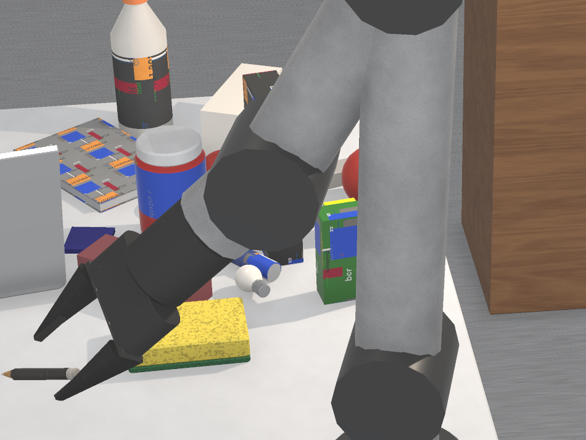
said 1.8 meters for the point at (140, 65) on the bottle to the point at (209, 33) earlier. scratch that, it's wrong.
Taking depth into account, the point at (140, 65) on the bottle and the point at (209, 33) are 2.4 meters apart.
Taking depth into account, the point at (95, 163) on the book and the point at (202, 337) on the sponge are 0.4 meters apart.
